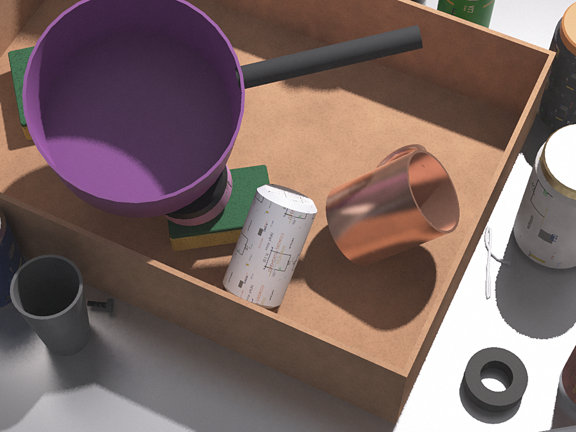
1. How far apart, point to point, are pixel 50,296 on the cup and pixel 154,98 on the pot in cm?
around 22.3 cm
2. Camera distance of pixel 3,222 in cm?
around 105.4 cm
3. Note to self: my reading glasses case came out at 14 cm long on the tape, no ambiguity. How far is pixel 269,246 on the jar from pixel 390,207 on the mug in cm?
around 12.2 cm
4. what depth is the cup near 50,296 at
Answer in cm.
around 108.6 cm
